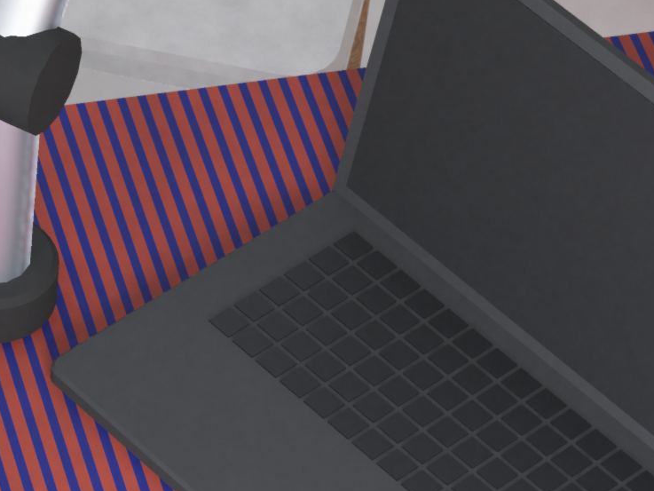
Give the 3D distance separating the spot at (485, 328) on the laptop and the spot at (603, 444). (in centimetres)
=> About 10 centimetres, straight-line.
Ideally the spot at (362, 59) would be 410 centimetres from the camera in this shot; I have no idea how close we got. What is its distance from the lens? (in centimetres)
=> The spot at (362, 59) sits about 375 centimetres away.
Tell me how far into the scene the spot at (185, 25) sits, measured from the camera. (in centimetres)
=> Around 308 centimetres.
